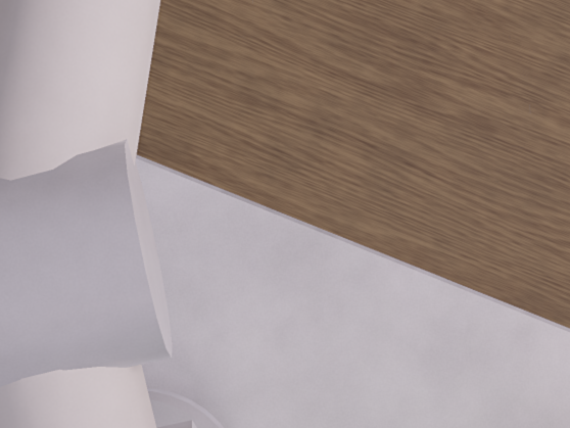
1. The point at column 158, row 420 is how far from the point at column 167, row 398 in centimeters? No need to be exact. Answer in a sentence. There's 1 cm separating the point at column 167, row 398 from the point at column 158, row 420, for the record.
The vector from the point at column 167, row 398 to the point at column 158, row 420 has a length of 1 cm.
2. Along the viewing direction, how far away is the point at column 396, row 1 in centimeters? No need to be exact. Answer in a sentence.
Along the camera's viewing axis, the point at column 396, row 1 is 153 cm out.
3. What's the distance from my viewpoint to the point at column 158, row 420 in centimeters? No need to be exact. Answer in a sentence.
The point at column 158, row 420 has a depth from the camera of 68 cm.
